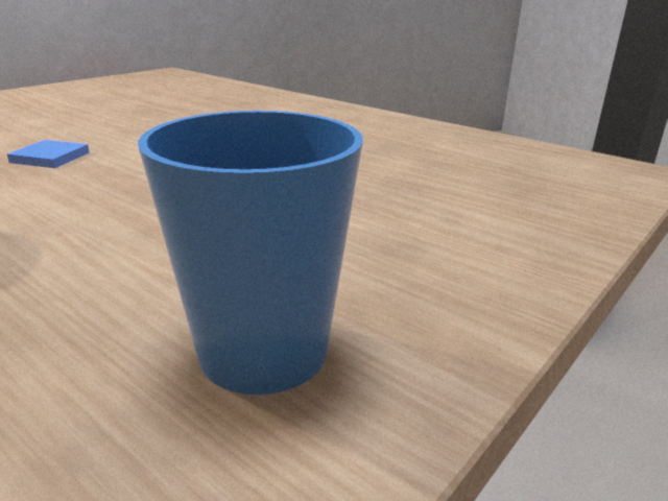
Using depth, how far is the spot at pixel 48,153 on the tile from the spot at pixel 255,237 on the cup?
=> Around 14.4 inches
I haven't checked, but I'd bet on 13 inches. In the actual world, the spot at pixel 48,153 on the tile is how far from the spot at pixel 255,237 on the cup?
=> Around 14.4 inches
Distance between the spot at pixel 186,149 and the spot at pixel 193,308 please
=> Around 2.6 inches
